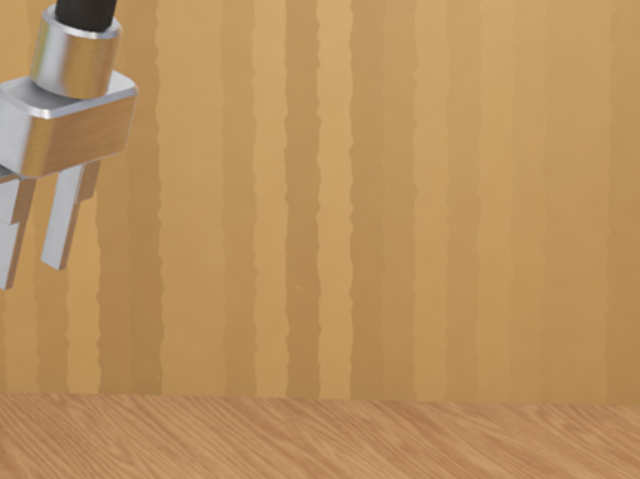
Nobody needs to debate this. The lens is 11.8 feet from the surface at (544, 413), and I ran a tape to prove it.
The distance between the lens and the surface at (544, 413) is 11.8 feet.
